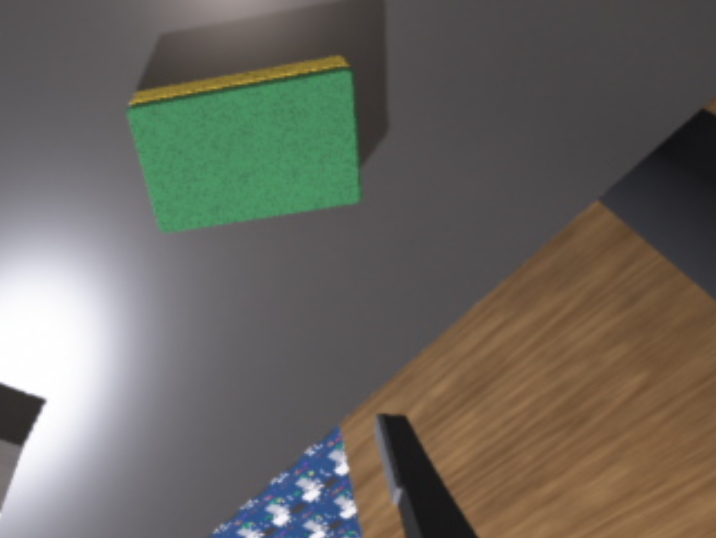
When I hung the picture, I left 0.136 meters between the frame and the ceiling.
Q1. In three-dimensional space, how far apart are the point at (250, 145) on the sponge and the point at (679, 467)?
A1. 0.523 meters

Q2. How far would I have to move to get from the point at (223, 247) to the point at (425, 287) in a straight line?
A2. 0.12 meters

